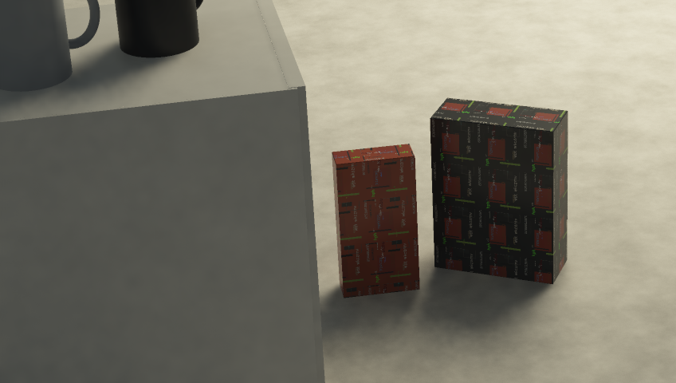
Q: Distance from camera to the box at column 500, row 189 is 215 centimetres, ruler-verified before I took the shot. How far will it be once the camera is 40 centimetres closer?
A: 175 centimetres.
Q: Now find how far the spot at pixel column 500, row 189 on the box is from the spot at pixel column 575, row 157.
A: 39 centimetres.
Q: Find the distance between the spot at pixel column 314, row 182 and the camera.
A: 248 centimetres.
